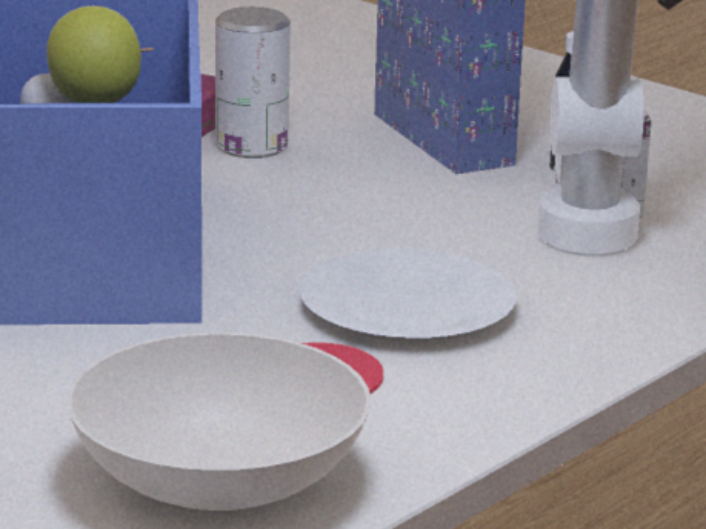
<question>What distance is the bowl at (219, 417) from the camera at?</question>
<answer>1.51 m.</answer>
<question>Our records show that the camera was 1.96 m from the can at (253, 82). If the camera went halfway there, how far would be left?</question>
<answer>0.98 m.</answer>
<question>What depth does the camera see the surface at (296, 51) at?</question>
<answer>2.28 m.</answer>
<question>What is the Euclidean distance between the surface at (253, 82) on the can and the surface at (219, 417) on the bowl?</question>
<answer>0.52 m.</answer>
